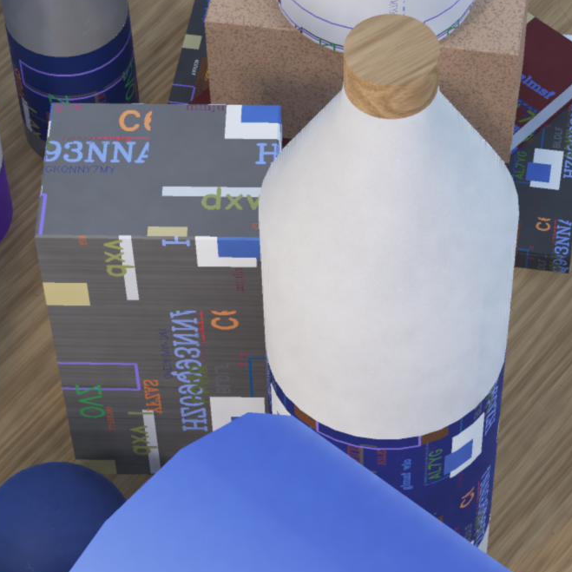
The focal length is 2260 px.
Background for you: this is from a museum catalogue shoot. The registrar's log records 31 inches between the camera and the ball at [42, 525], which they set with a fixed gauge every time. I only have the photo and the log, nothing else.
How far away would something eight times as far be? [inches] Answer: 248 inches
